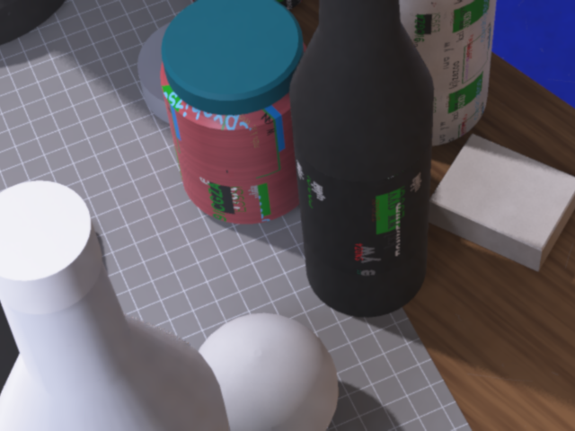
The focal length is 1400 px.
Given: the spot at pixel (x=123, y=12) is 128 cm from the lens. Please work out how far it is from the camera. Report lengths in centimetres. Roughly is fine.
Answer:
128 cm
